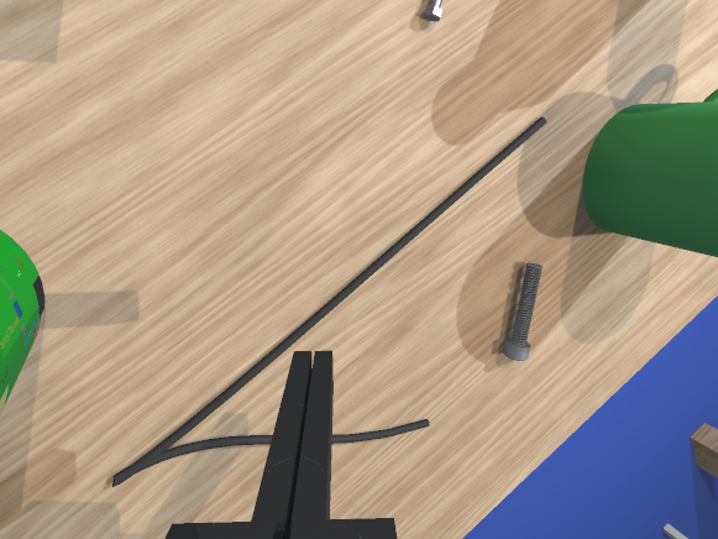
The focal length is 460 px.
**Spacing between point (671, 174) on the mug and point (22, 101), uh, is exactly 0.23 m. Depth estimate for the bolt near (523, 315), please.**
0.225 m

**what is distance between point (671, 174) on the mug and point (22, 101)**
0.23 m

